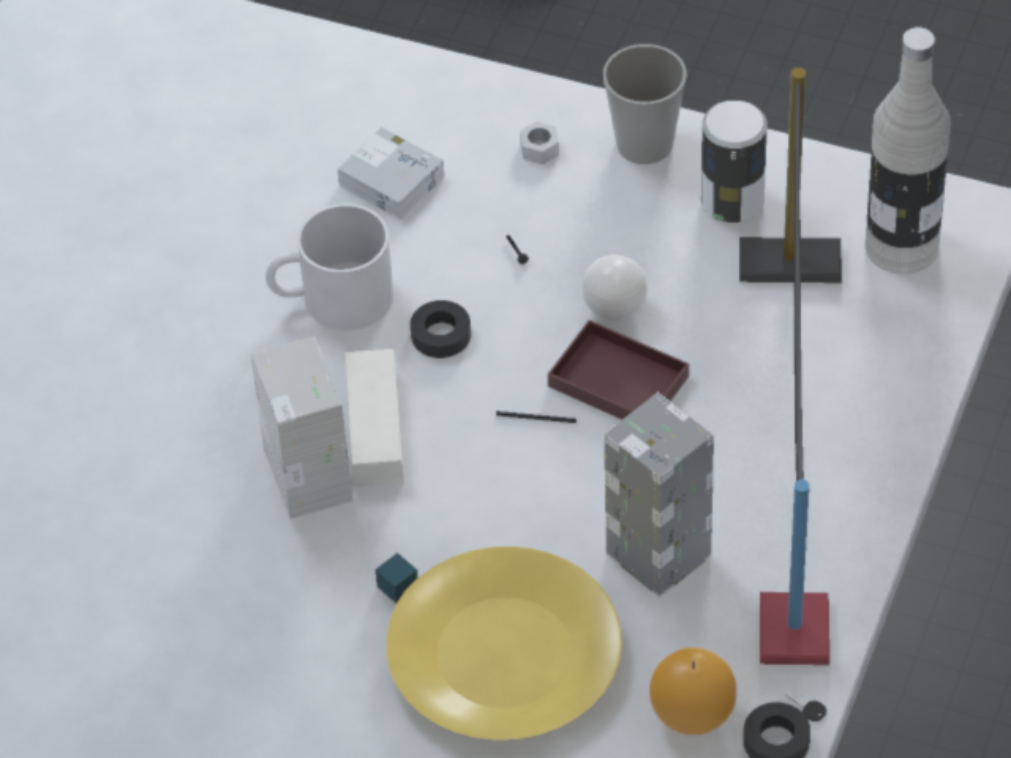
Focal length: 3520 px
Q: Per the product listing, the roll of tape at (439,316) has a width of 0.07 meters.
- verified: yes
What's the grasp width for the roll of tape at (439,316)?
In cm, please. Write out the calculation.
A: Real span = 7.0 cm, as given
So the width is 7.0 cm.
